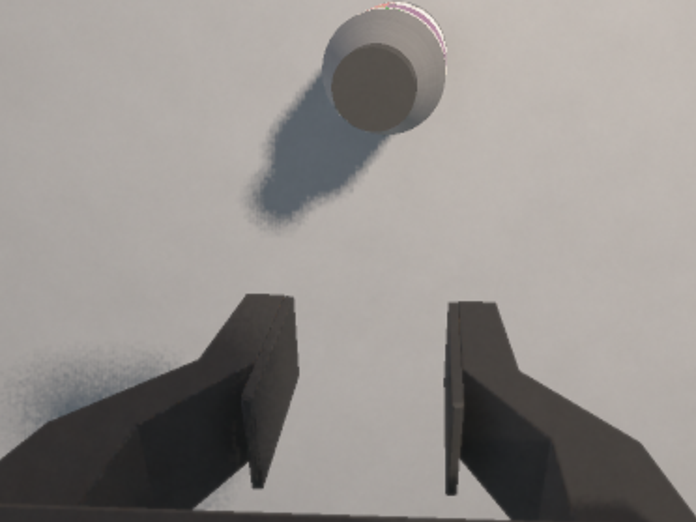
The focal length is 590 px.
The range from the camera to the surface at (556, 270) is 35 cm.
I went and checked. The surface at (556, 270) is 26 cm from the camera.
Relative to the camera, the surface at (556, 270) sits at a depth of 26 cm.
